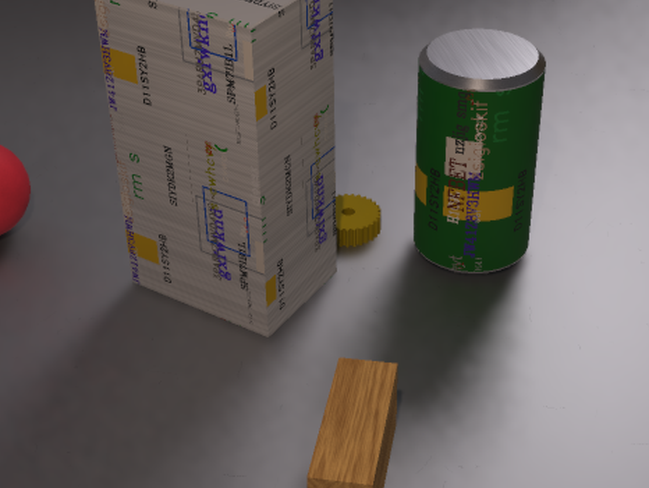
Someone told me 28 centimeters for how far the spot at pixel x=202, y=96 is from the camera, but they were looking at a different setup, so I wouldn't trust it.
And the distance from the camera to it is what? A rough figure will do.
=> roughly 56 centimeters
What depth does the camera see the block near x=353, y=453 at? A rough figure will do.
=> roughly 51 centimeters
